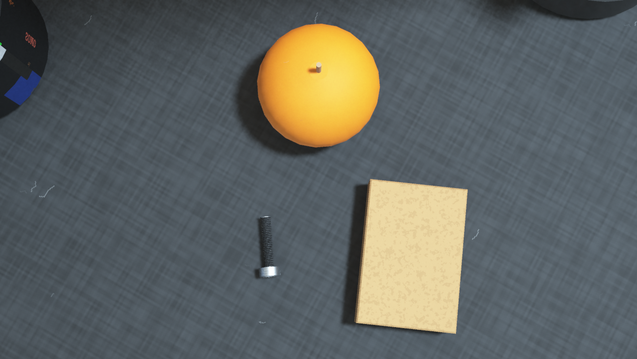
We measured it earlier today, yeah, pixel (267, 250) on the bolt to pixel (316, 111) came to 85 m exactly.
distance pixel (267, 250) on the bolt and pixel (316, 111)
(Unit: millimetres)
Roughly 85 mm. The 85 m figure must have the wrong number or unit.
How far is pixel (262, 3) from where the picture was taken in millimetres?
459 mm
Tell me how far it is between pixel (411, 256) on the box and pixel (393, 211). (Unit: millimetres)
26 mm
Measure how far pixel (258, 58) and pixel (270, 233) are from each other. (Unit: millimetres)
101 mm
